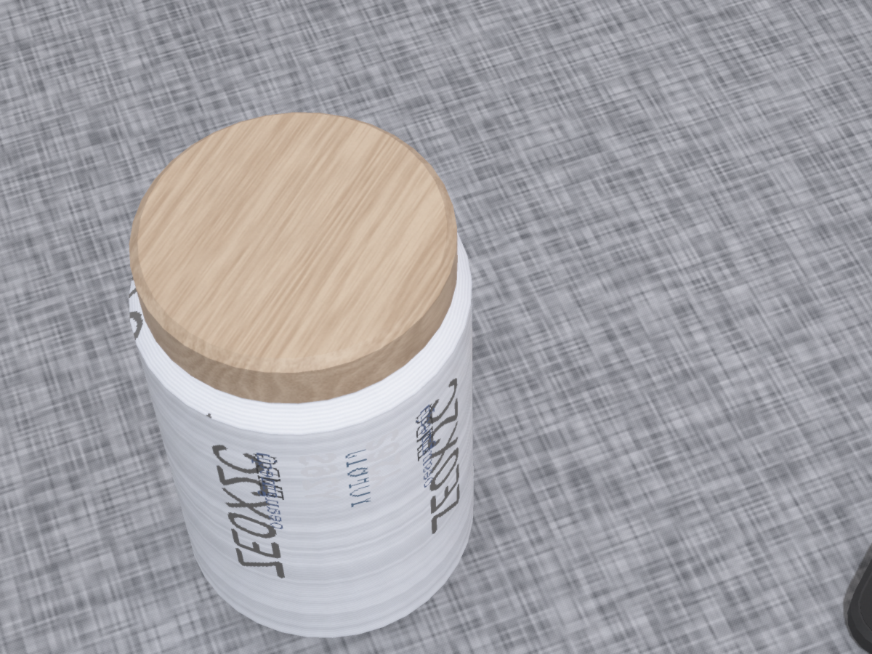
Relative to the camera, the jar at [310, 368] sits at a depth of 35.5 centimeters.
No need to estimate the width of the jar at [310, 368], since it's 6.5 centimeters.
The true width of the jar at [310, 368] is 6.5 centimeters.
